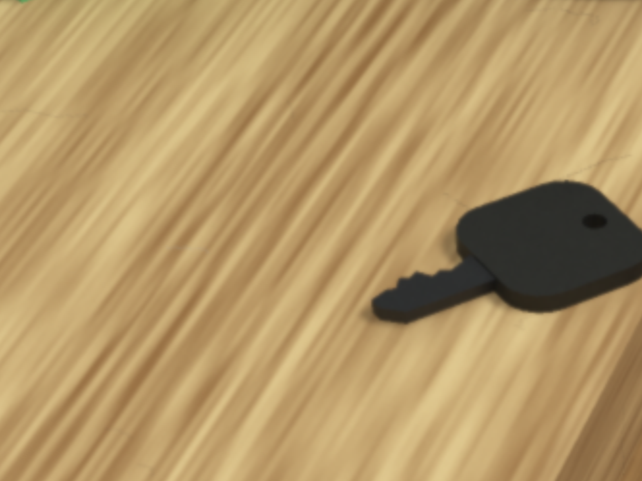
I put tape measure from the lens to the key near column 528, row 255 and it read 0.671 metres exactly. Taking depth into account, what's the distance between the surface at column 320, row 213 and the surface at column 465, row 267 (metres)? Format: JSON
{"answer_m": 0.04}
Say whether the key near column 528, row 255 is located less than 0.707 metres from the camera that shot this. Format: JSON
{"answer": true}
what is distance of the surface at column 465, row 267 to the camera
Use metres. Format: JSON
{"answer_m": 0.67}
